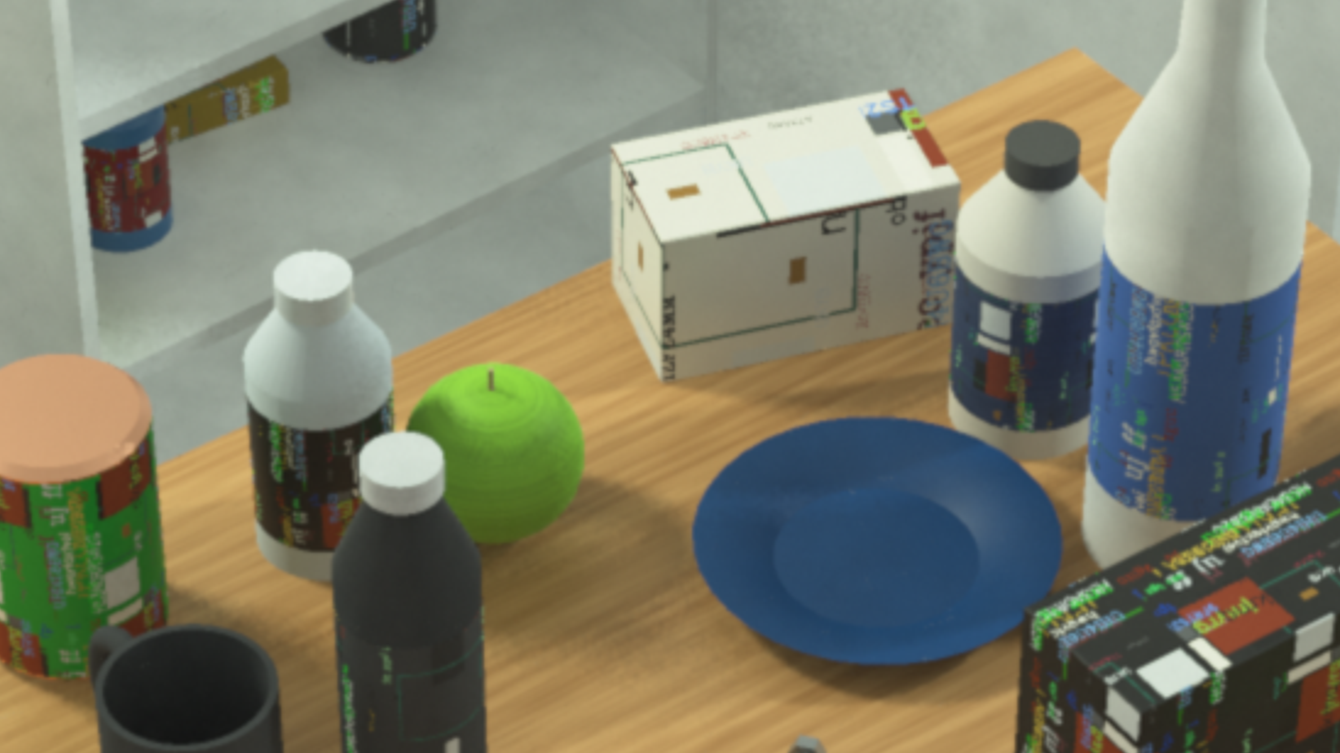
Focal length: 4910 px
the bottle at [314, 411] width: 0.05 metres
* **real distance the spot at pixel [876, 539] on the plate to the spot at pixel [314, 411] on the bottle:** 0.21 metres
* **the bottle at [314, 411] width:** 0.05 metres
